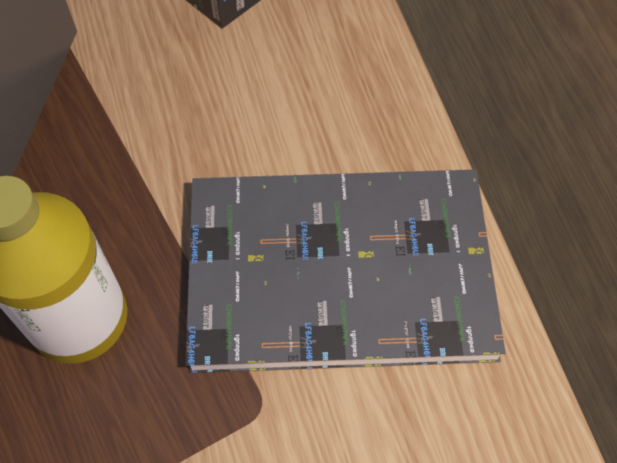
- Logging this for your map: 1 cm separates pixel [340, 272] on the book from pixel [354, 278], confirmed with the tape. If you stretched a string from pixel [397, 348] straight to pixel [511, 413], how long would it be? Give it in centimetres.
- Straight line: 8.1 cm.
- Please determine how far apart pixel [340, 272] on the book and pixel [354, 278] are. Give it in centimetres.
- I get 1 cm.
